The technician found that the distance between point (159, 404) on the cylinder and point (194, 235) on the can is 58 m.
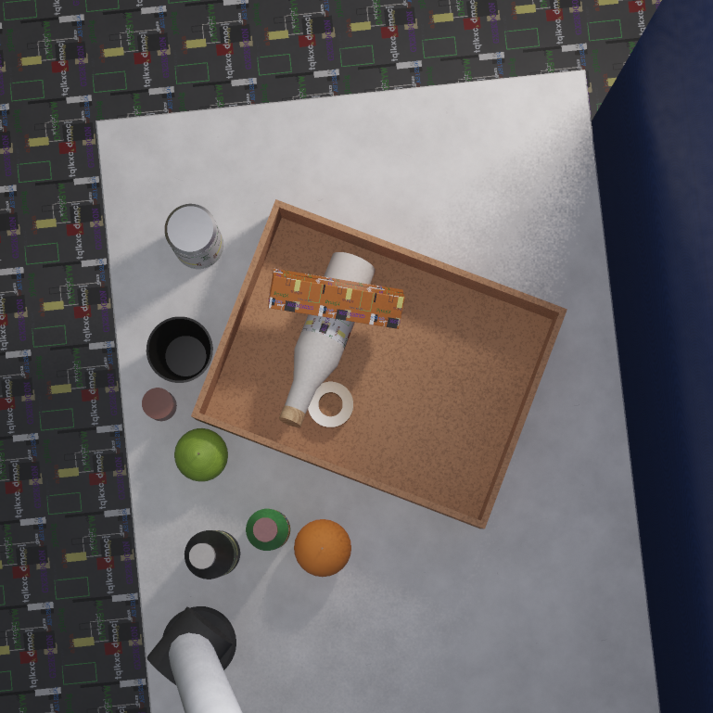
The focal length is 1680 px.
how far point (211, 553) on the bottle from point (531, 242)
about 0.62 m
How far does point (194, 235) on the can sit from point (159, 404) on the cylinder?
About 0.23 m, going by the photo. Is 58 m a typo?
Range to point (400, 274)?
about 2.23 m
